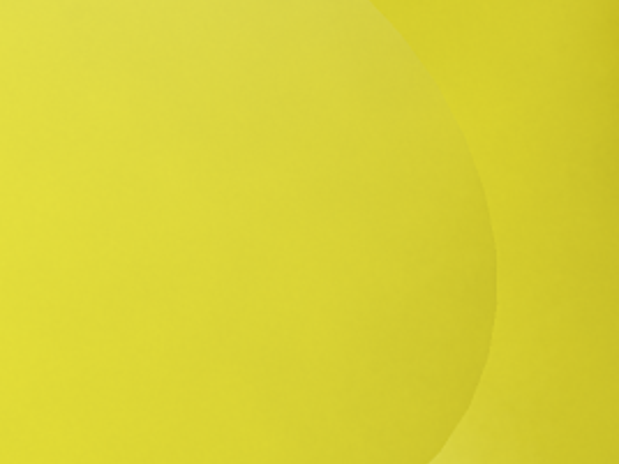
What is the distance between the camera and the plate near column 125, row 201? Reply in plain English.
I'd say 49.3 centimetres.
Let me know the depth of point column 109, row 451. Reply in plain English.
The camera is 46.8 centimetres from point column 109, row 451.
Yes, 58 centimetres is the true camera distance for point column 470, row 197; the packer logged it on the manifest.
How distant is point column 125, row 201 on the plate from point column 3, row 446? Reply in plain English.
6.1 centimetres
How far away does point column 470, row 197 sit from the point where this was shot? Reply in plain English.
It's 58 centimetres, as stated.
